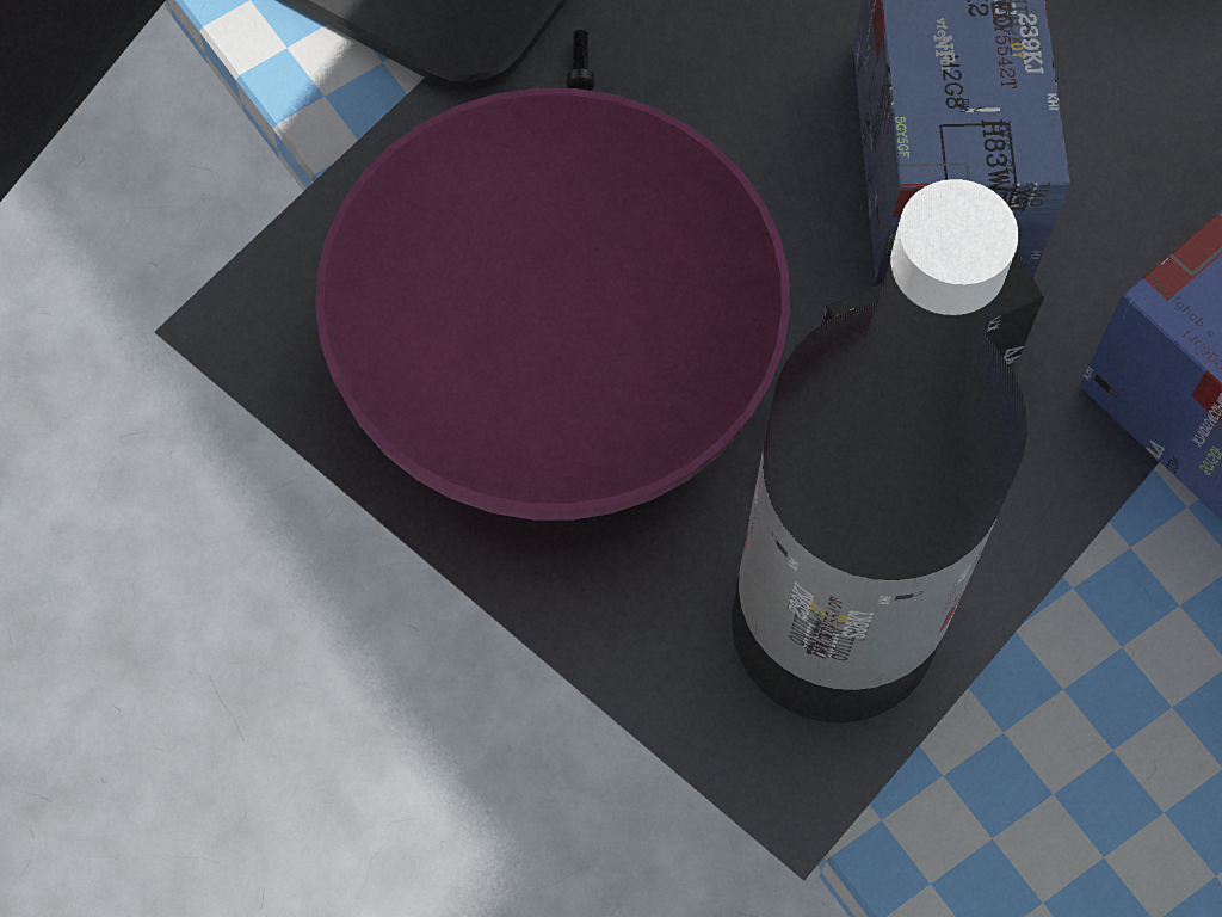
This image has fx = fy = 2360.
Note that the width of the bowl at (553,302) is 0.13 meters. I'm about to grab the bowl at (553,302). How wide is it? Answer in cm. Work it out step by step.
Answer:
Real size = 13.0 cm (given)
There's nothing to calculate: the width is 13.0 cm.
